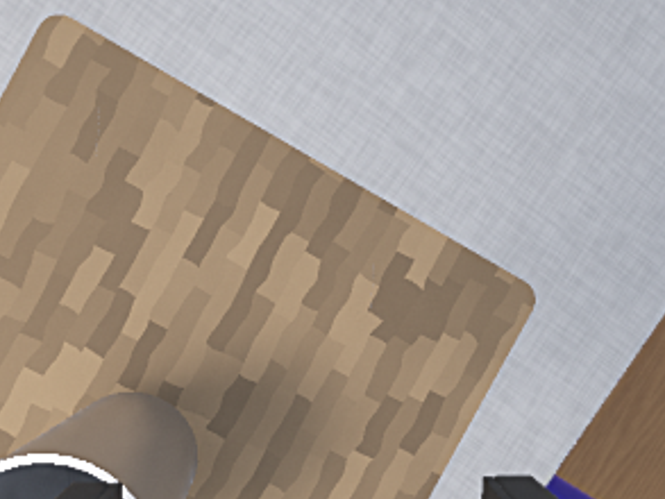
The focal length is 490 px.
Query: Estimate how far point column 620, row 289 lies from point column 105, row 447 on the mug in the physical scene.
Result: Close to 30.2 centimetres.
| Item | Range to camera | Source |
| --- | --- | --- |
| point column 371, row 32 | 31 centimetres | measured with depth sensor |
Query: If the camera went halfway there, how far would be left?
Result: That comes to 15.5 centimetres.
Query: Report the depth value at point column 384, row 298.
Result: 29.5 centimetres.
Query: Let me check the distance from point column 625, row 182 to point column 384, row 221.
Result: 15.3 centimetres
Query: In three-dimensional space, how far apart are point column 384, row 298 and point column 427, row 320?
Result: I get 3 centimetres.
